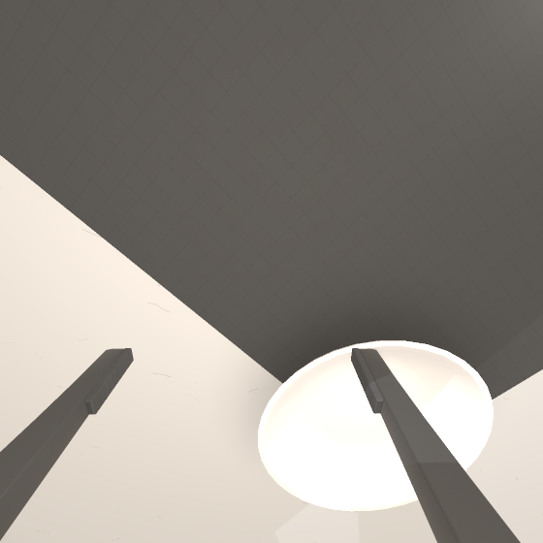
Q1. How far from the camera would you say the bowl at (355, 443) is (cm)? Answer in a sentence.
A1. The bowl at (355, 443) sits about 17.9 cm away.

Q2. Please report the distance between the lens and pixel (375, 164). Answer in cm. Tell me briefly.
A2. 12.2 cm, roughly.

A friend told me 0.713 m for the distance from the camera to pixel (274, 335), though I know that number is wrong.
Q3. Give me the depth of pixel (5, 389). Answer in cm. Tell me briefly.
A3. Approximately 16.4 cm.

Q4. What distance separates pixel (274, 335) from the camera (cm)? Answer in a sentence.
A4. I'd say 15.3 cm.

